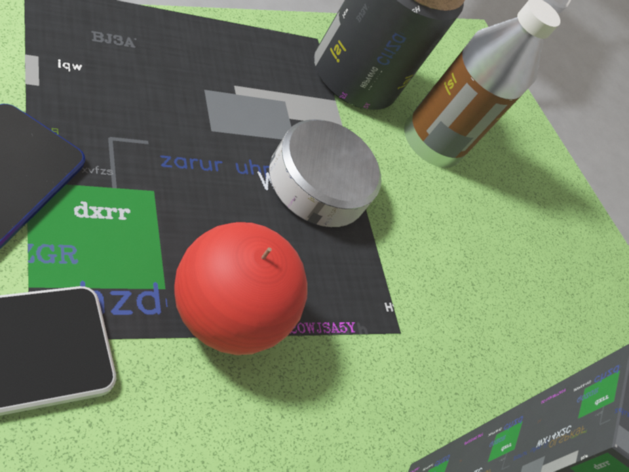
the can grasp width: 8 cm
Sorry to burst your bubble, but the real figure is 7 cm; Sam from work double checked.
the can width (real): 7 cm
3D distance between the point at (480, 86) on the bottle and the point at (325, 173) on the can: 13 cm
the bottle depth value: 50 cm
